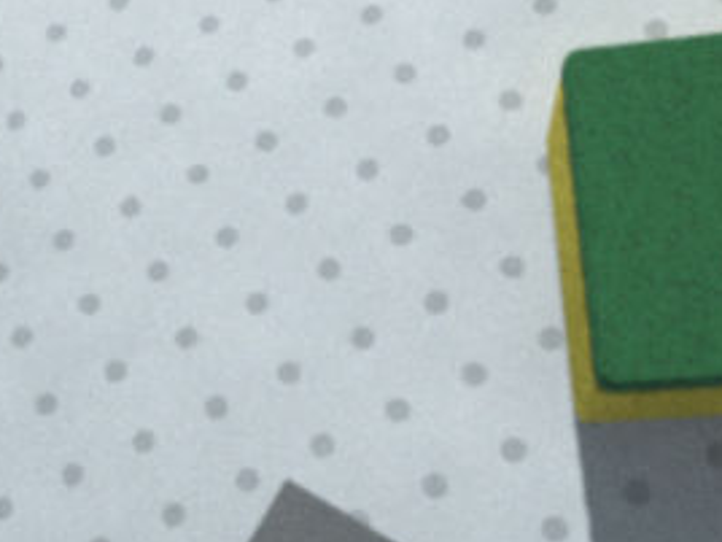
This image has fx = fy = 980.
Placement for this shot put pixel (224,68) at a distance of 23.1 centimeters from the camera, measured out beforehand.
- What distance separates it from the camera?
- 23.1 centimeters
